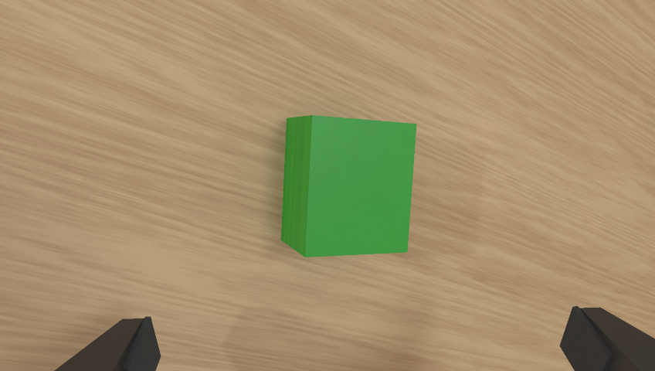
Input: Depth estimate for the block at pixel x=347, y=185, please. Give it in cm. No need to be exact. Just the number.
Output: 12
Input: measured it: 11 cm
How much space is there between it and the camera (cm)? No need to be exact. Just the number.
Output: 11
